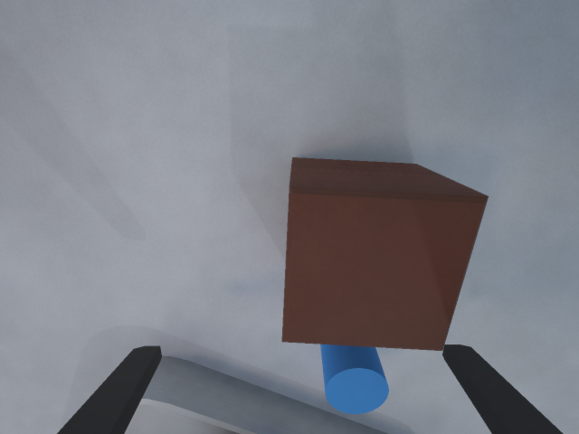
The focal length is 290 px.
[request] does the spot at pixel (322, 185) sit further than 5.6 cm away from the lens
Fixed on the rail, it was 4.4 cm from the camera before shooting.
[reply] no
